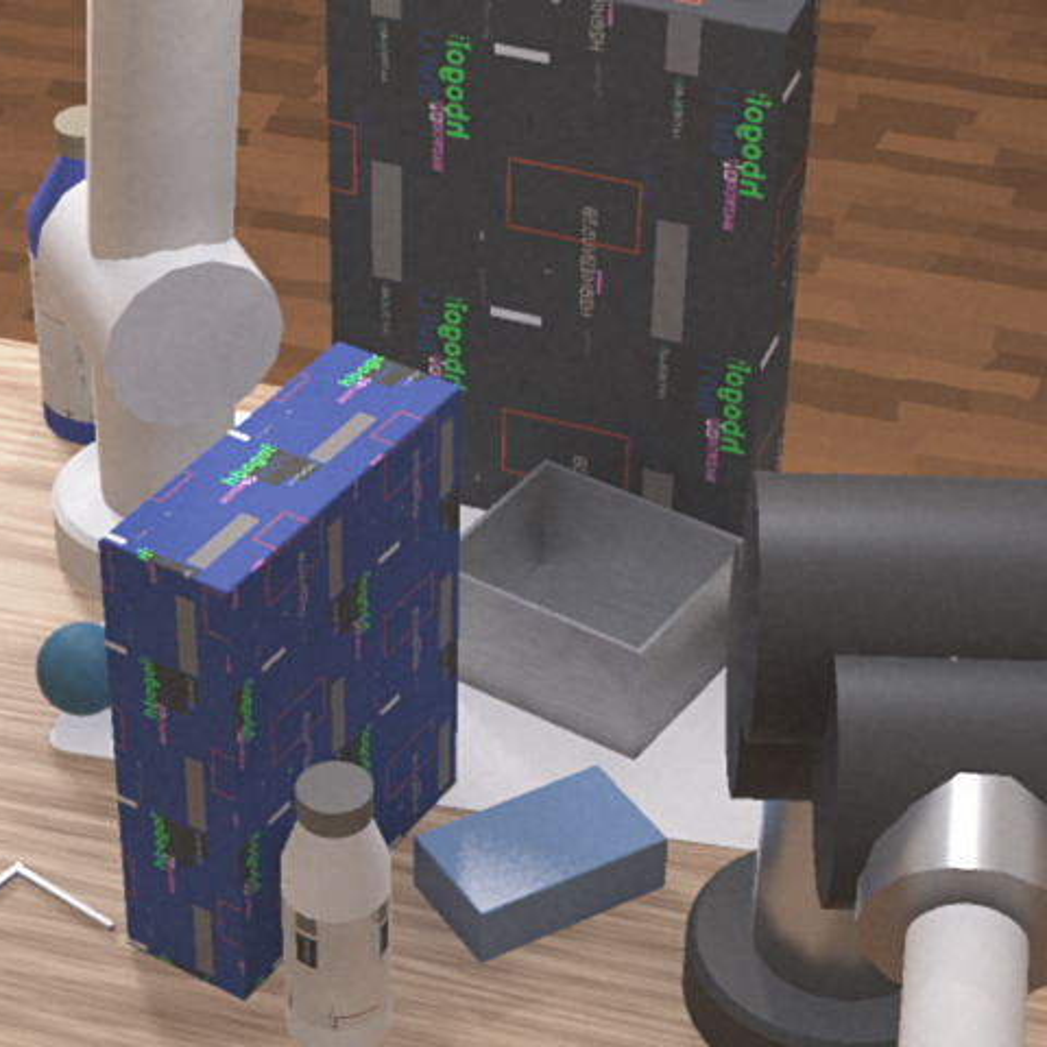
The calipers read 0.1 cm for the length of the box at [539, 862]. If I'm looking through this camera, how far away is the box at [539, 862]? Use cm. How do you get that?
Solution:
0.1 cm can't be right, so I'll go by the picture.
True size ≈ 9.8 cm
Edge pixels: (433, 906), (646, 817)
Apparent size = √((646 − 433)² + (906 − 817)²) = 231 px
Focal length ≈ 3200 px
Distance from the camera = focal length × true size ÷ apparent size = 3200 × 9.8 ÷ 231 = 135.8 cm
